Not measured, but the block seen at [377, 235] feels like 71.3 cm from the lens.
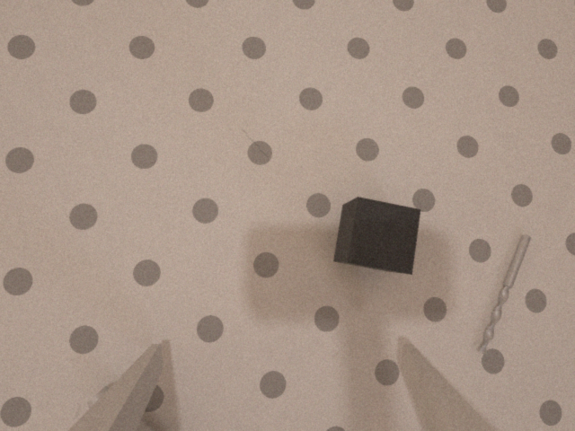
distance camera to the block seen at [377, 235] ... 12.3 cm.
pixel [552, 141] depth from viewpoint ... 16.2 cm.
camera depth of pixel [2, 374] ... 12.7 cm.
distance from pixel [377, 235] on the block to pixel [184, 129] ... 8.7 cm.
